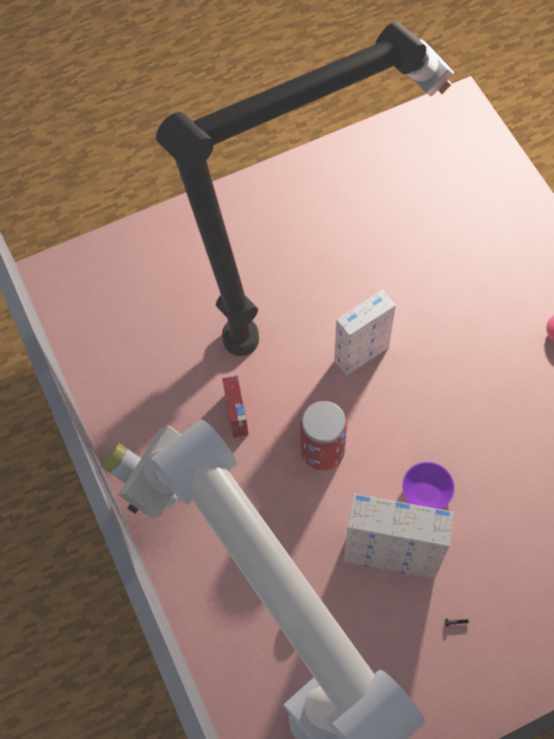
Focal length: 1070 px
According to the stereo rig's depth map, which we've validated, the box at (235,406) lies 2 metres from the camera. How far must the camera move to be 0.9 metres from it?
It works out to 1.1 metres.
